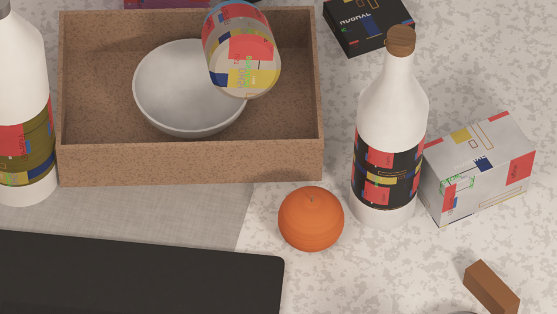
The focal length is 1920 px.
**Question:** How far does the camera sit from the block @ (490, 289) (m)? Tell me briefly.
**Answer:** 2.1 m or so.

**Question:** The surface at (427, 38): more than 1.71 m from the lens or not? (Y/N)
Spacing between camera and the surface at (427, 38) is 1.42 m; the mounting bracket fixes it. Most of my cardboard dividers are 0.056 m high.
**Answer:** N.

